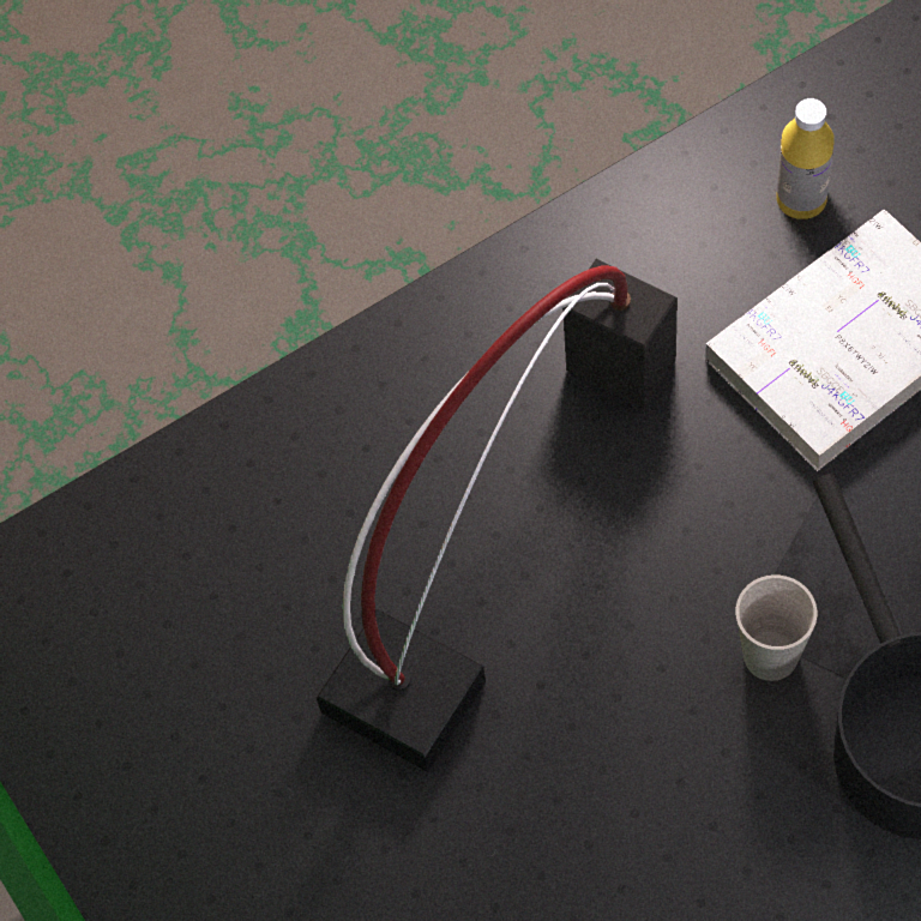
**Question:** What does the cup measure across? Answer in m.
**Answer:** 0.07

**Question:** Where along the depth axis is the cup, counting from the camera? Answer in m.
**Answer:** 2.28

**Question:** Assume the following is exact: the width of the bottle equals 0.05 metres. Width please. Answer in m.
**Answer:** 0.05

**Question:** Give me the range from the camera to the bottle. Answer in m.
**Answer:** 2.25

